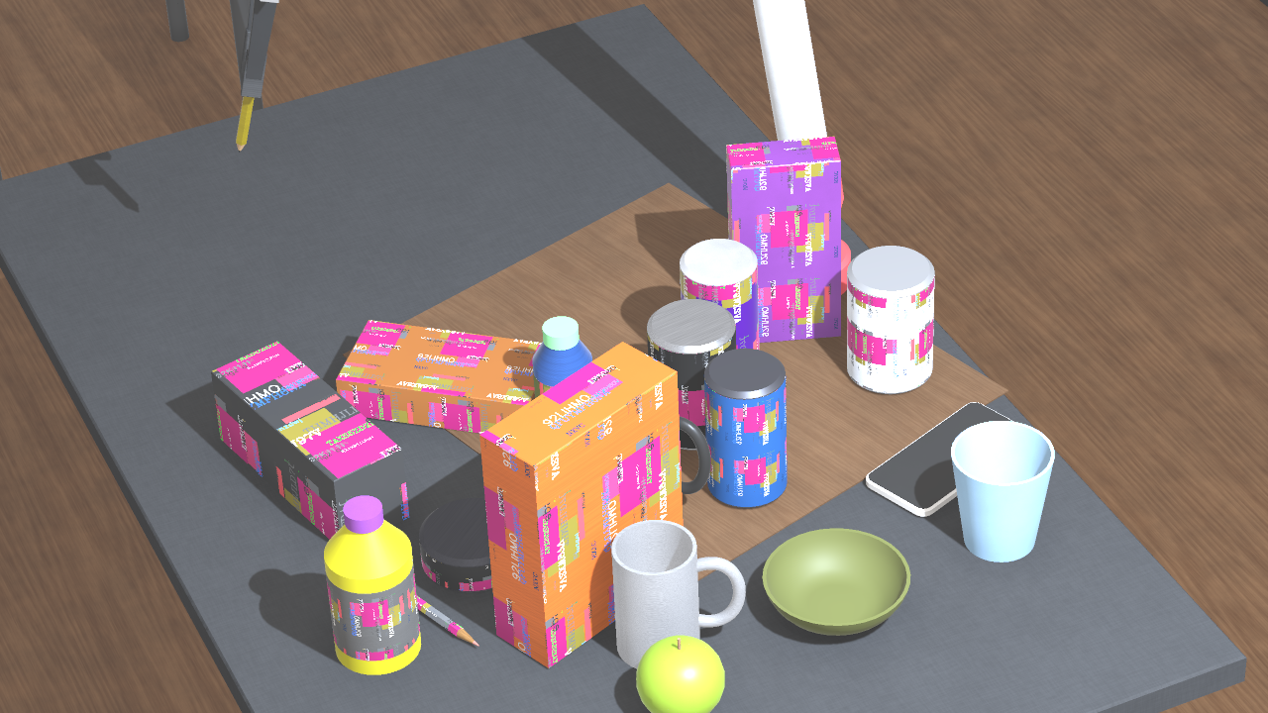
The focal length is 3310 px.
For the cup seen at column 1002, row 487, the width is 7 cm.
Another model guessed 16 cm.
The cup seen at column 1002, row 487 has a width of 7 cm.
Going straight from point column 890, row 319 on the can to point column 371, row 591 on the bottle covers 53 cm.
